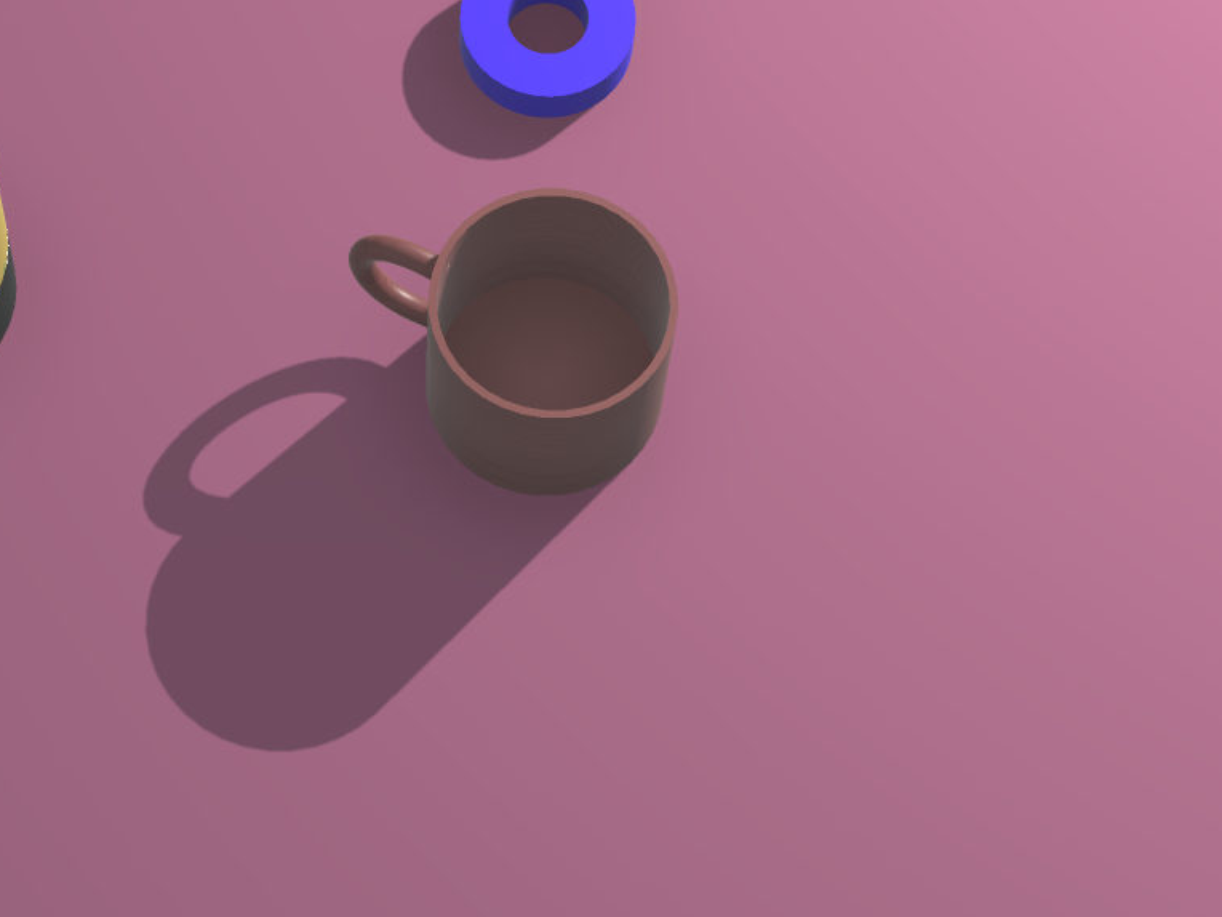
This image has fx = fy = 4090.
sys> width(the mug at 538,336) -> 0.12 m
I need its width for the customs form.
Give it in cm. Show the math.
Physical size = 12.0 cm, as given
So the width is 12.0 cm.
